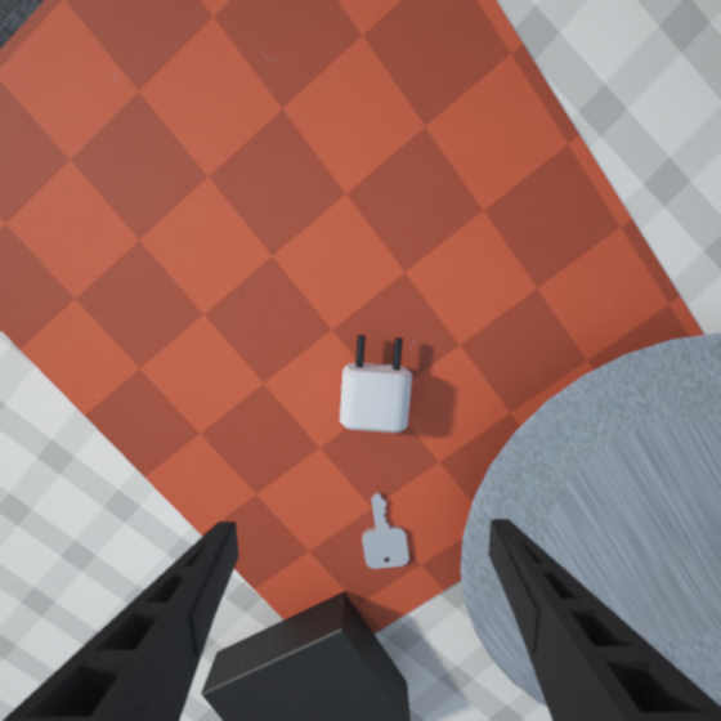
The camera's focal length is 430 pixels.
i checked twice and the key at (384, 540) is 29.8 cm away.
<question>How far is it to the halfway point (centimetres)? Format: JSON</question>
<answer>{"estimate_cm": 14.9}</answer>
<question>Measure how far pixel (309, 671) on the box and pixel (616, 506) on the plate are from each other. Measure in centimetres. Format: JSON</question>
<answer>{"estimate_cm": 23.1}</answer>
